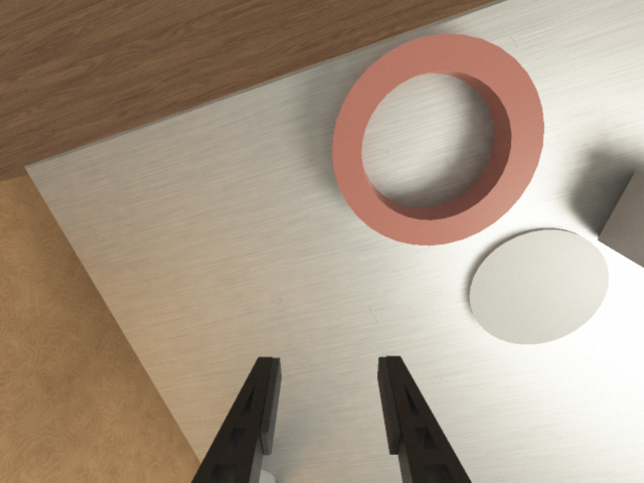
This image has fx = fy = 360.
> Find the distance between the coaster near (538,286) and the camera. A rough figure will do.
Relative to the camera, the coaster near (538,286) sits at a depth of 23 centimetres.
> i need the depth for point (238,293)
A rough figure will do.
Relative to the camera, point (238,293) sits at a depth of 26 centimetres.
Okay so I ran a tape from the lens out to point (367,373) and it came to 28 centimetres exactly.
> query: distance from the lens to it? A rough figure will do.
Seen from the camera, point (367,373) lies at a depth of 28 centimetres.
